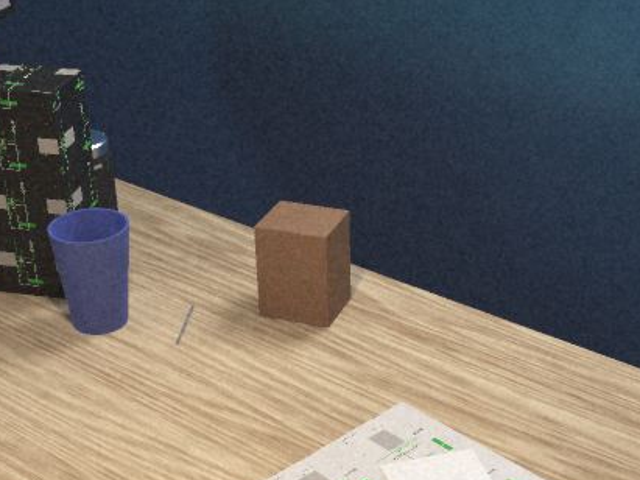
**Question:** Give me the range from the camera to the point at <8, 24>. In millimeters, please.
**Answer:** 2055 mm.

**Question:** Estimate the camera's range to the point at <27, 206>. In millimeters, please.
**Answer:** It's roughly 1183 mm from the lens.

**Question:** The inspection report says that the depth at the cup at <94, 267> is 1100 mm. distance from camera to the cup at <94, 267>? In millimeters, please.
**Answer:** It's 1100 mm away.

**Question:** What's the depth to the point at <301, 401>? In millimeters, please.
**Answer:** The depth is 1035 mm.

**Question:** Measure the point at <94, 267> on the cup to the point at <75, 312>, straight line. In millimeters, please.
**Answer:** I get 57 mm.

